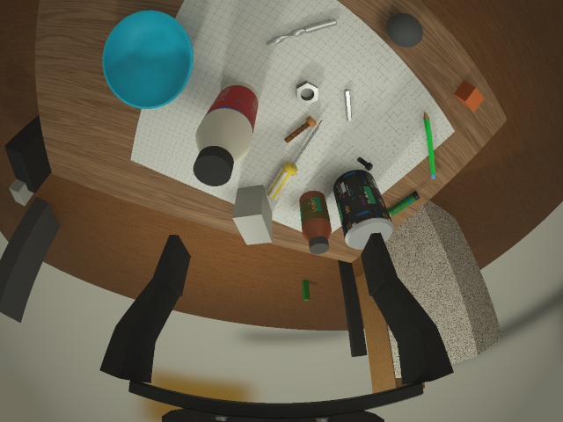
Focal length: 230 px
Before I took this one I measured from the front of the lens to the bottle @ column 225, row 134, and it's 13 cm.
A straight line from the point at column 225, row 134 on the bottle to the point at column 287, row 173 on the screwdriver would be 13 cm long.
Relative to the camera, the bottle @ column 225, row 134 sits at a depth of 13 cm.
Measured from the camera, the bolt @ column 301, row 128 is 22 cm away.
